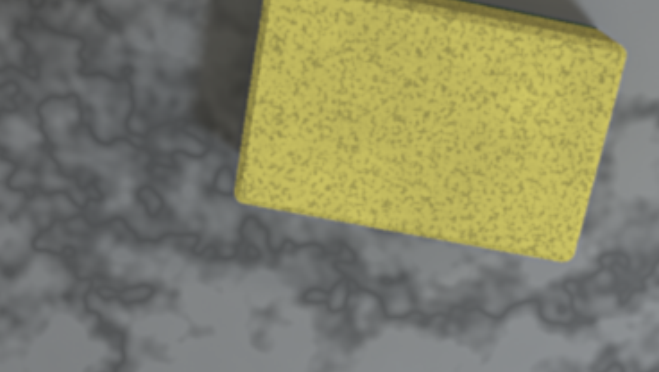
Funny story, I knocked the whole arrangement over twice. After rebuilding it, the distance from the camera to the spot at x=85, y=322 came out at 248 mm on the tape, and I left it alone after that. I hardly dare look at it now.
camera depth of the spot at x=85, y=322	248 mm.
